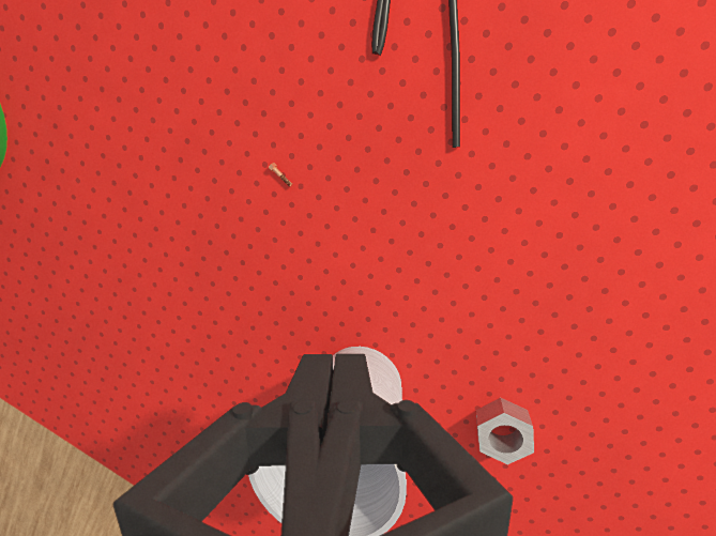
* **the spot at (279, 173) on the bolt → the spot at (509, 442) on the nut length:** 22.4 cm
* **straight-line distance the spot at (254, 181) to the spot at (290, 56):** 7.5 cm
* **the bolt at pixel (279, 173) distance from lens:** 23.5 cm
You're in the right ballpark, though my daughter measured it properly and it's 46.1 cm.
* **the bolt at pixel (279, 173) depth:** 46.1 cm
